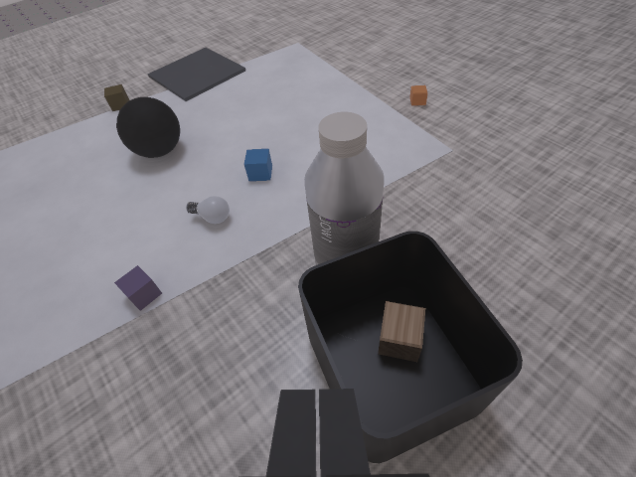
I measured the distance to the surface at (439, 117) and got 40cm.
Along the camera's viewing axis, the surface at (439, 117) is 40cm out.
